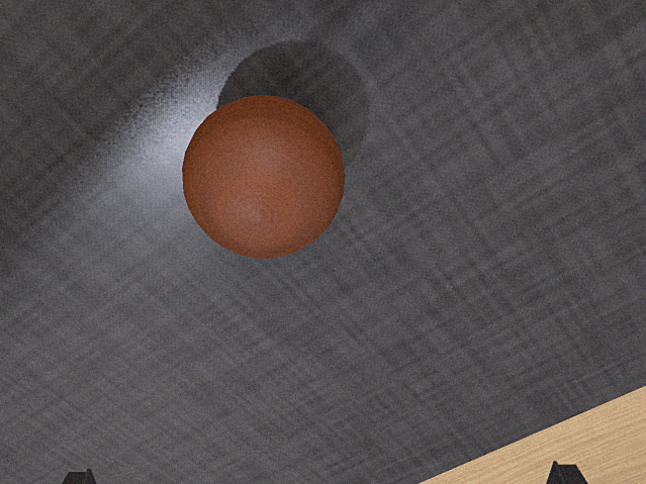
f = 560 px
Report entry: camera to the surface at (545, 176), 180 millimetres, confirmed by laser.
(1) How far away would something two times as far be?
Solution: That comes to 360 millimetres.
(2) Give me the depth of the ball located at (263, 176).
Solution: It's 134 millimetres away.
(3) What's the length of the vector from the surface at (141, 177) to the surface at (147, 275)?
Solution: Straight line: 39 millimetres.
